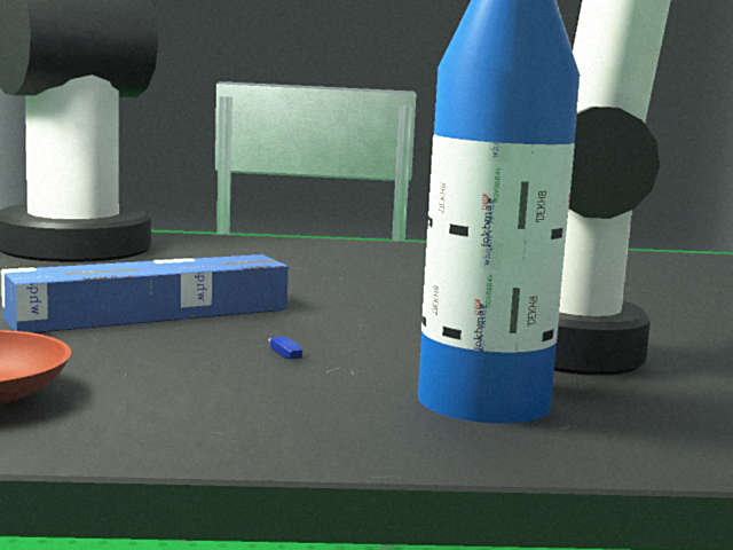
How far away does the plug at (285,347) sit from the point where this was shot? 25.2 inches
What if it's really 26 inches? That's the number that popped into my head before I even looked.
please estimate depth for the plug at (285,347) 25.2 inches
